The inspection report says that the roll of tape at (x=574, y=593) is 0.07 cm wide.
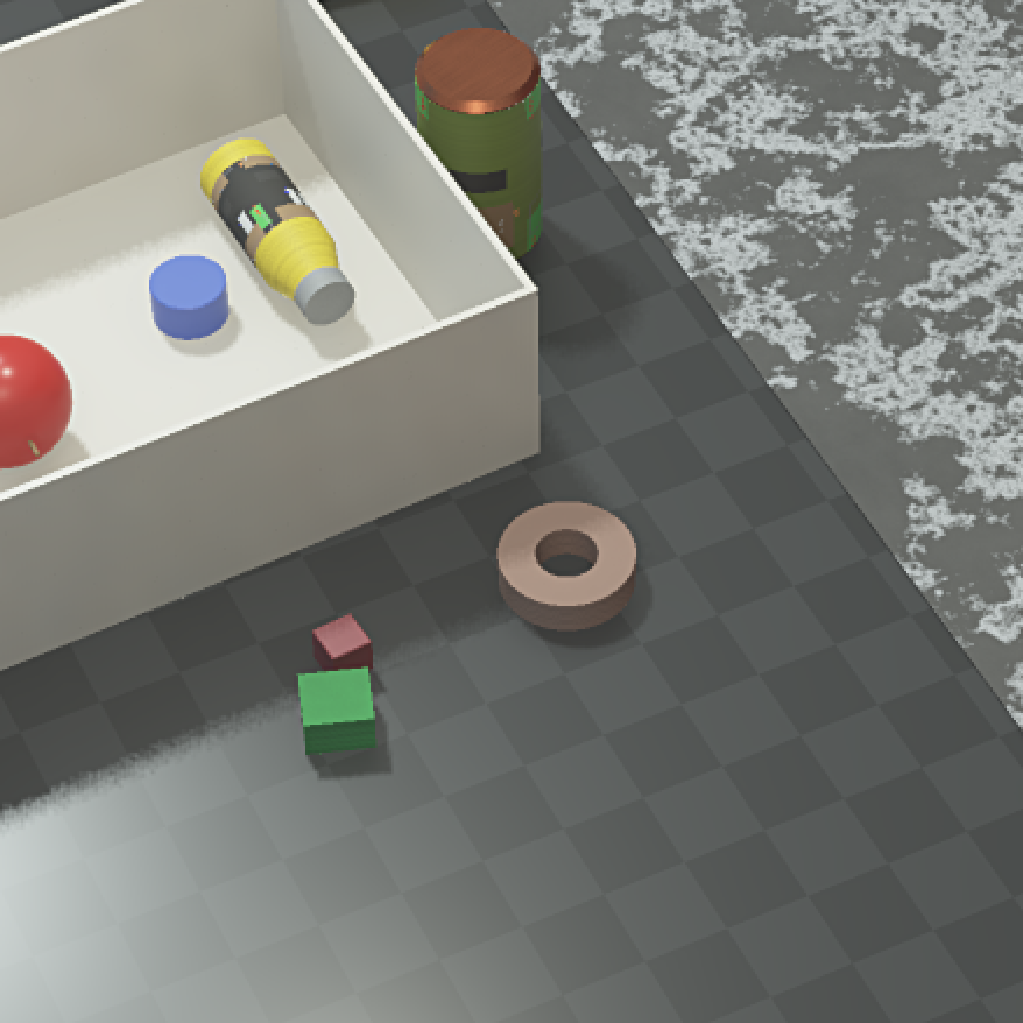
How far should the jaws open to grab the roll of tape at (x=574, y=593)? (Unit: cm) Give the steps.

0.07 cm can't be right, so I'll go by the picture.
Depth: about 192.0 cm
Opposite edges: (499, 565), (635, 565)
Span in the image = 635 - 499 = 136 px
Focal length: about 3830 px
True span = depth * span in the image / focal length = 192.0 * 136 / 3830 = 6.8 cm
